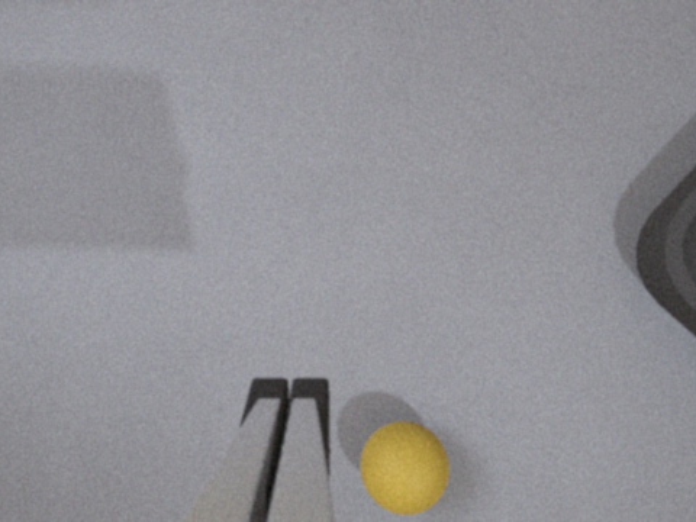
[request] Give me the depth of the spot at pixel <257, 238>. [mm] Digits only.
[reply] 270
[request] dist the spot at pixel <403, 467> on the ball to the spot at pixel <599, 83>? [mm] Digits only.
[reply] 196
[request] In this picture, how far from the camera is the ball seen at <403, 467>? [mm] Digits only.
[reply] 223
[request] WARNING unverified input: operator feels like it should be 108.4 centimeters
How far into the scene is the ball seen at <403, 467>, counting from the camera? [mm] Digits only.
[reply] 223
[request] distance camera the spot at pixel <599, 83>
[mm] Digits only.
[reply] 265
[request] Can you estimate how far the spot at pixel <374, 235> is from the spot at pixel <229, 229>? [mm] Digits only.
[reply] 70
